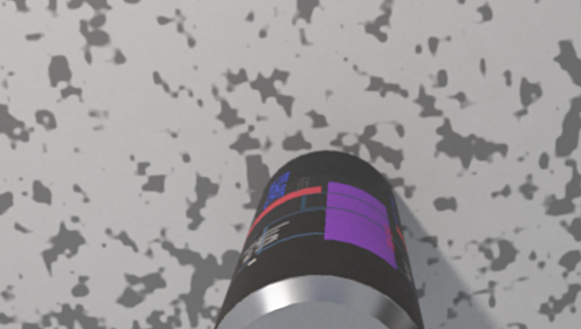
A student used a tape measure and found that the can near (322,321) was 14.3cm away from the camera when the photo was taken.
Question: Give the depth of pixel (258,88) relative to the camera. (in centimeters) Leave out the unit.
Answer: 24.6

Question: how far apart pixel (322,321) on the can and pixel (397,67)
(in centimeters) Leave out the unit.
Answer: 11.8

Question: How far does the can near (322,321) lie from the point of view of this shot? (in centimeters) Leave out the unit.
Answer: 14.3

